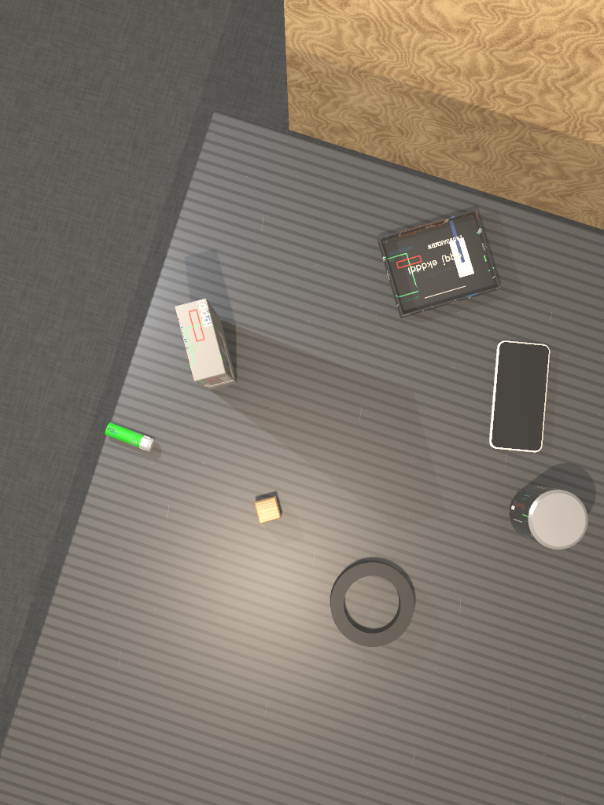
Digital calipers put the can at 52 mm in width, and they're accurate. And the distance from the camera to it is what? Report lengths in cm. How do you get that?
Actual size = 5.2 cm (your figure)
Endpoints: (542, 545), (553, 488)
Apparent size = √((553 - 542)² + (545 - 488)²) = 58 px
Focal length ≈ 870 px
Distance = focal length × actual size / apparent size = 870 × 5.2 / 58 = 78.0 cm
